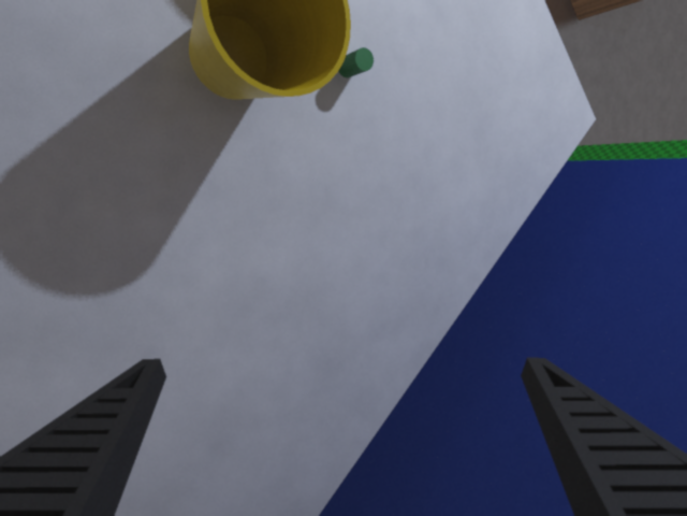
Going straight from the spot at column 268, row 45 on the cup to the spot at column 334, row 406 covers 12 inches.
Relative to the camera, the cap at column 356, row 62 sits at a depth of 12.4 inches.
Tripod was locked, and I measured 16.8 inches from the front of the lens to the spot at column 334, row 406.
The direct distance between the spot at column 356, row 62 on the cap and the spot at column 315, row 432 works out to 13.4 inches.
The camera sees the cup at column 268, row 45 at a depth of 12.7 inches.
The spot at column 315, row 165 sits 14.6 inches from the camera.
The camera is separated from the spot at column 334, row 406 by 16.8 inches.
